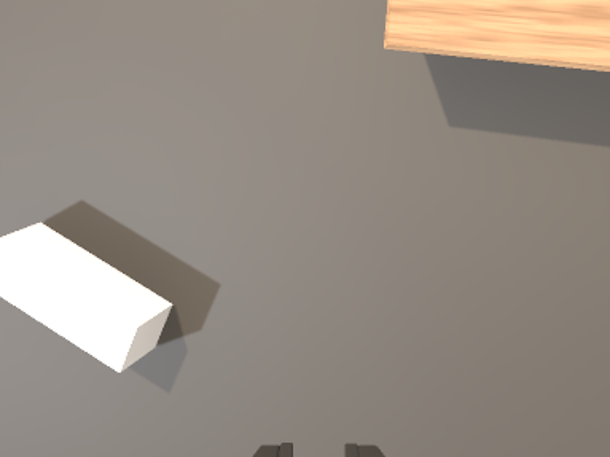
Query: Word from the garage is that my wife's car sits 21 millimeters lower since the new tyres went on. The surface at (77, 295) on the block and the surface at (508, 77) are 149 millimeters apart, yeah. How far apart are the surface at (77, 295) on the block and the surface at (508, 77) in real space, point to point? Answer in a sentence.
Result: It comes to 149 millimeters.
